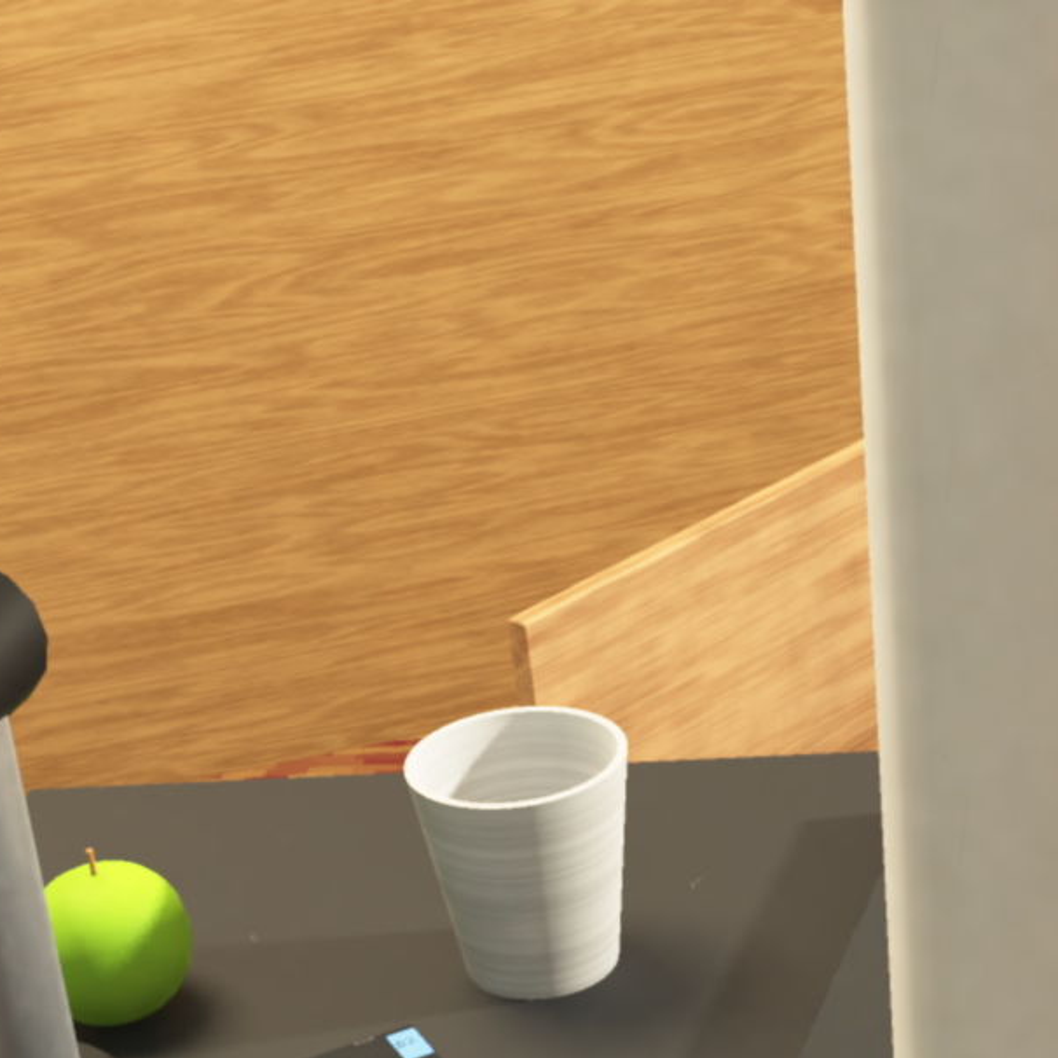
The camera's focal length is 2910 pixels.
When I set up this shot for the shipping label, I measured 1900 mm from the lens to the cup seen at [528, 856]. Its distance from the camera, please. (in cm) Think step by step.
Depth = 190.0 cm (as stated)
Answer: 190.0 cm
